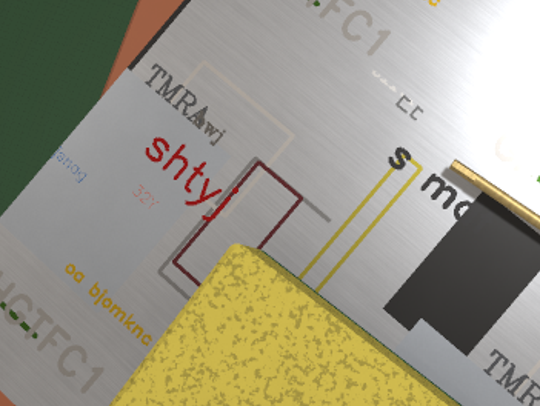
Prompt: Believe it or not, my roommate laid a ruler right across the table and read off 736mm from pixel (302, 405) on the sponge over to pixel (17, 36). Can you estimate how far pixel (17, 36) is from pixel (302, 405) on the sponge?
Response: Going straight from pixel (302, 405) on the sponge to pixel (17, 36) covers 736mm.

